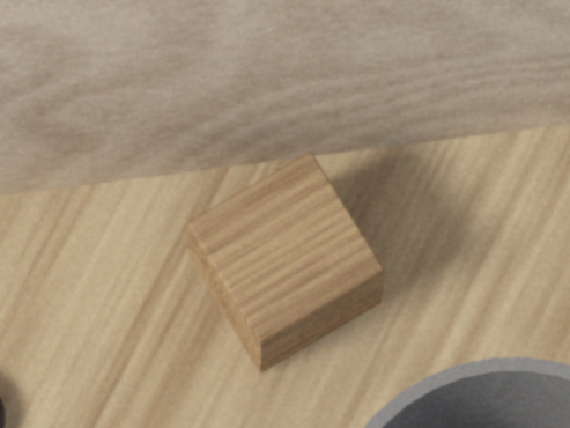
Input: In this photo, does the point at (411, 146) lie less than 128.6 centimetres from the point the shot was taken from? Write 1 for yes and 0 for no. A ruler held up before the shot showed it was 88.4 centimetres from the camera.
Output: 1
